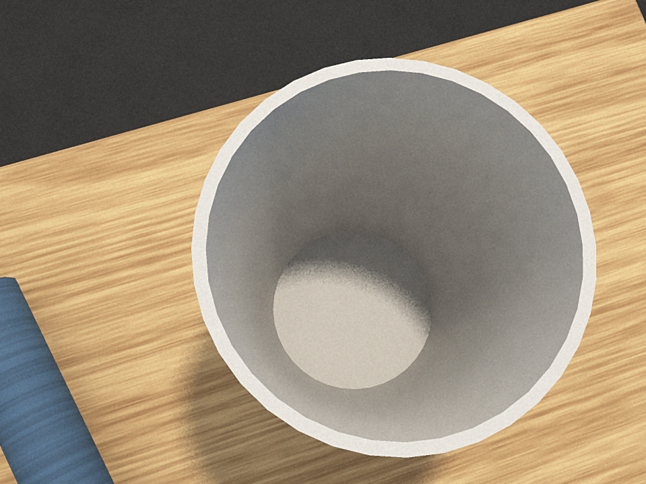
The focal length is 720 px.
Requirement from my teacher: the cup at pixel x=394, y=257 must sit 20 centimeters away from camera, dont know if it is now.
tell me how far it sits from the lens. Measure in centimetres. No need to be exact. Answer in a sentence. The camera sees the cup at pixel x=394, y=257 at a depth of 26 centimeters.
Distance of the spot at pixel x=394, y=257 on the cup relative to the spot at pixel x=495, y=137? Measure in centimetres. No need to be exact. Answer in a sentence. A straight line from the spot at pixel x=394, y=257 on the cup to the spot at pixel x=495, y=137 would be 9 centimeters long.
